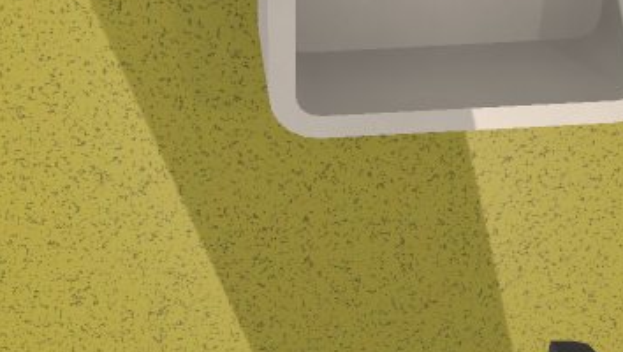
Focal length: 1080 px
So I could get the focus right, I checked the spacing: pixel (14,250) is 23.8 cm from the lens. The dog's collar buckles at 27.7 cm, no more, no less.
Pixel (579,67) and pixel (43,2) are 10.4 cm apart.
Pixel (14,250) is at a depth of 23.8 cm.
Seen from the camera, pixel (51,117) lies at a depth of 21.9 cm.
